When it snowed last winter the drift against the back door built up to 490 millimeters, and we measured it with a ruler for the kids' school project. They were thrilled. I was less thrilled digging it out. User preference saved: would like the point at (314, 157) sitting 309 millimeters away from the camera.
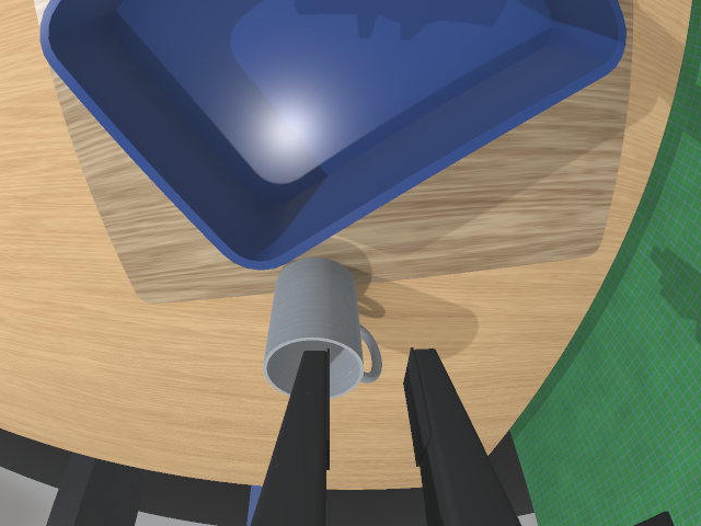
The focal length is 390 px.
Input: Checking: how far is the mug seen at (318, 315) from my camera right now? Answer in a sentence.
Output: The depth of the mug seen at (318, 315) is 297 millimeters.
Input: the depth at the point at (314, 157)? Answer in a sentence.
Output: Relative to the camera, the point at (314, 157) sits at a depth of 303 millimeters.
